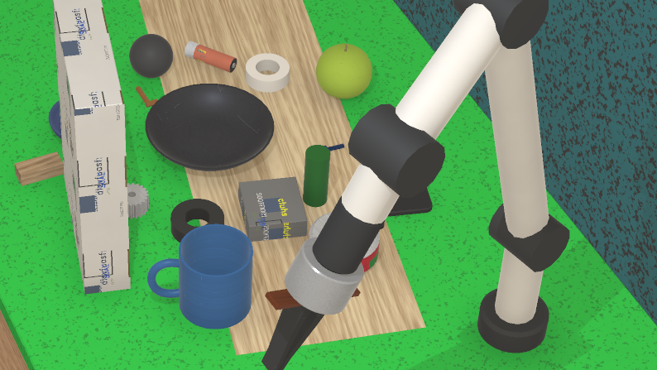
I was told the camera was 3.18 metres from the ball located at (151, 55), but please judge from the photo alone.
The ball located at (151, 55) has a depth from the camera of 2.4 metres.
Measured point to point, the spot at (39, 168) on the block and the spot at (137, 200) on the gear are 0.14 metres apart.
